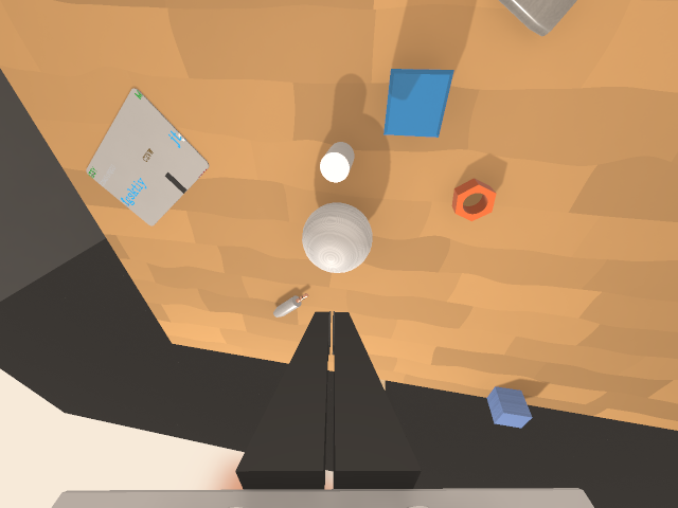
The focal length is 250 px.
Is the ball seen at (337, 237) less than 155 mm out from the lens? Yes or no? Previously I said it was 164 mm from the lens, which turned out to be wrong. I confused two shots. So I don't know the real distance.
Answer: Yes
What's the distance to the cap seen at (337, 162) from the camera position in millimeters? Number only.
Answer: 128
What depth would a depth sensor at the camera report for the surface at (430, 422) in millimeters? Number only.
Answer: 2214
